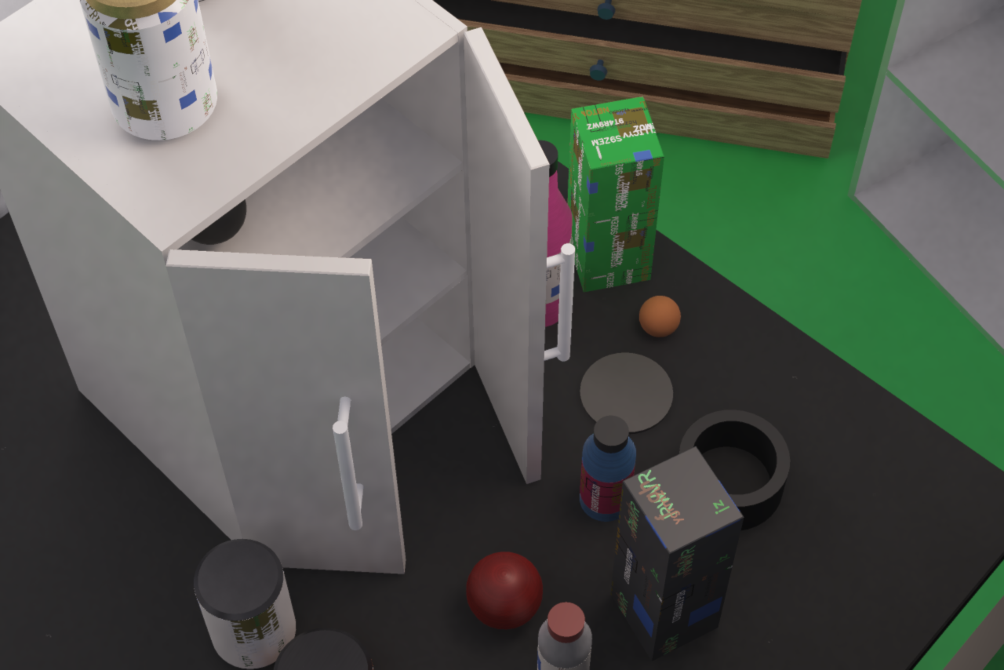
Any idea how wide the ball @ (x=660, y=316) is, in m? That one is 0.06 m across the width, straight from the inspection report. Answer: 0.06 m
